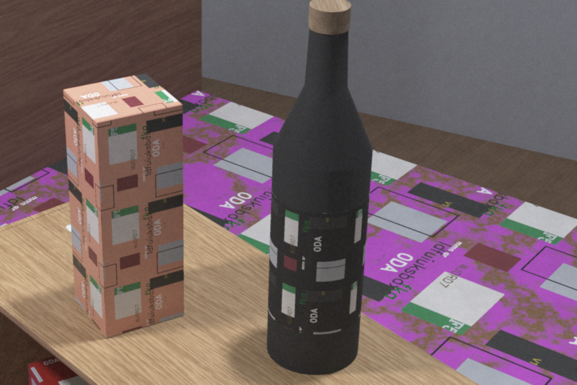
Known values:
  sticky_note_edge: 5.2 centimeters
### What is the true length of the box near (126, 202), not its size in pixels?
21.1 centimeters

